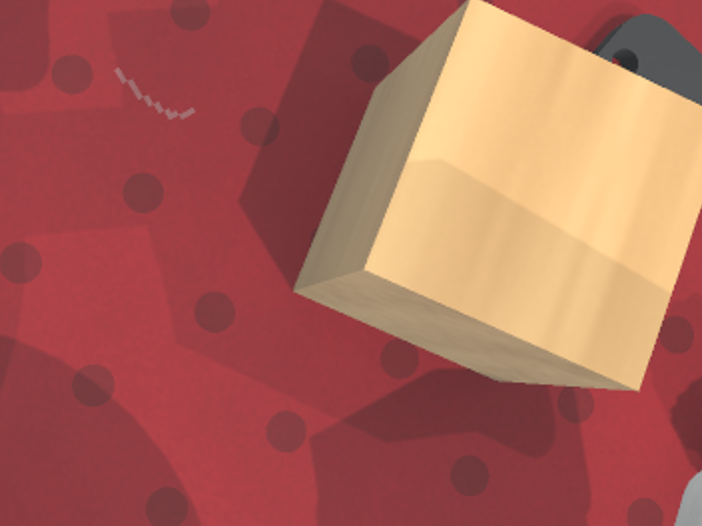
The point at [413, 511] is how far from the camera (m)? 0.114
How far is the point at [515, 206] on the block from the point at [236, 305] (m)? 0.039
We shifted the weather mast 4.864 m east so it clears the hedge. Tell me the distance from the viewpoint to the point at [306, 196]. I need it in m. 0.114
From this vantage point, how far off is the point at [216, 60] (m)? 0.112
